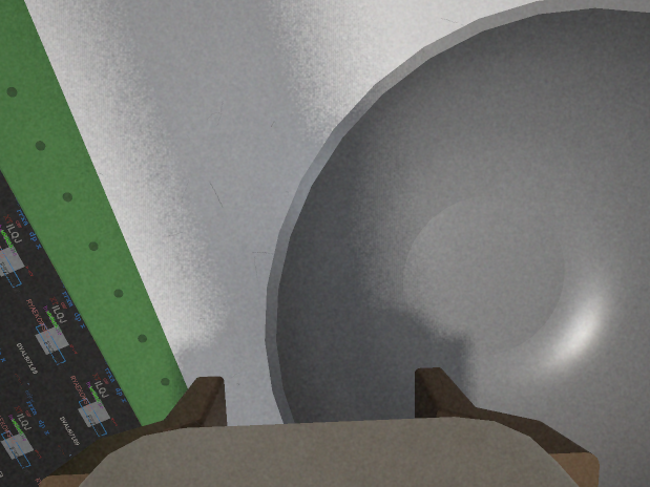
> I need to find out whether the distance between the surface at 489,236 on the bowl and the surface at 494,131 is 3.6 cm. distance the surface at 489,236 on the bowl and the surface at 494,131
Just about 4.1 cm.
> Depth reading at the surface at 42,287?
Roughly 87.6 cm.
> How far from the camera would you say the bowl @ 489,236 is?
Maybe 16.4 cm.
